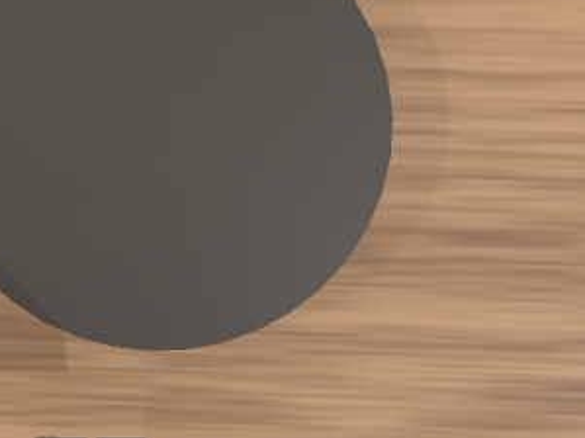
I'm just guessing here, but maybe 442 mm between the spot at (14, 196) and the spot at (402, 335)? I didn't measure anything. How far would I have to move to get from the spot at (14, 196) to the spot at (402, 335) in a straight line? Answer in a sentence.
The spot at (14, 196) and the spot at (402, 335) are 60 mm apart.

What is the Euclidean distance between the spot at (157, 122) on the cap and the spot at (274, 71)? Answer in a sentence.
The vector from the spot at (157, 122) on the cap to the spot at (274, 71) has a length of 15 mm.

